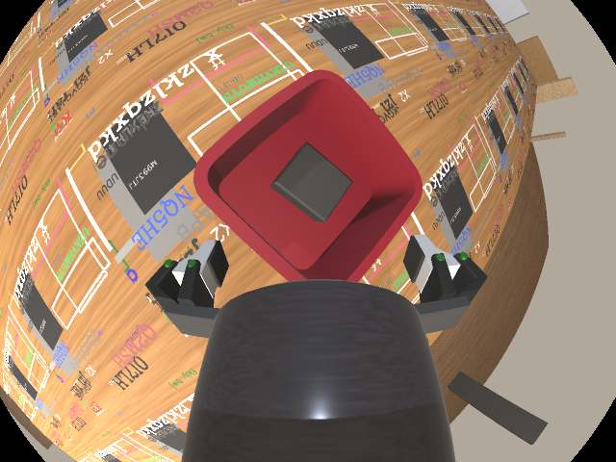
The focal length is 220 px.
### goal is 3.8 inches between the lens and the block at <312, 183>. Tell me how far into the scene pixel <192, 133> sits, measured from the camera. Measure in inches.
4.6 inches

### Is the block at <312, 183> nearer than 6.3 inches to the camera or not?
yes

